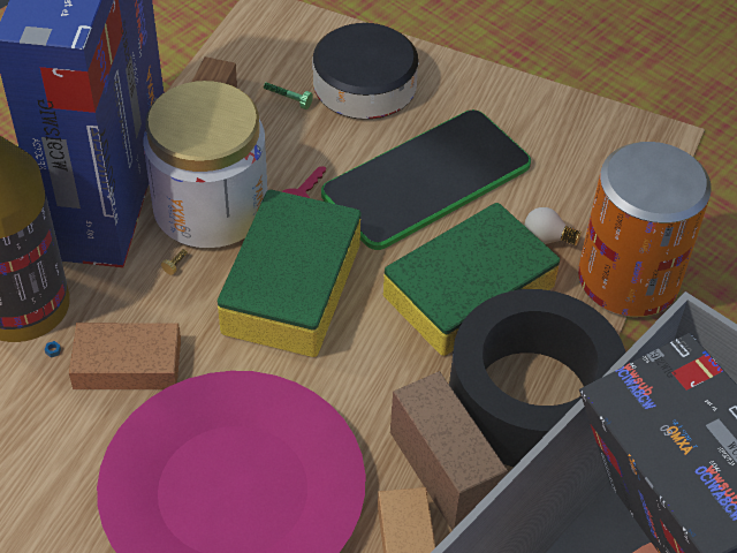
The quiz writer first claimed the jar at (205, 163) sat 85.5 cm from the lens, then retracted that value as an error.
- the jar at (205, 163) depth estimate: 92.1 cm
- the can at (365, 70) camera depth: 106.6 cm
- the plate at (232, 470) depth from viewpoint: 87 cm
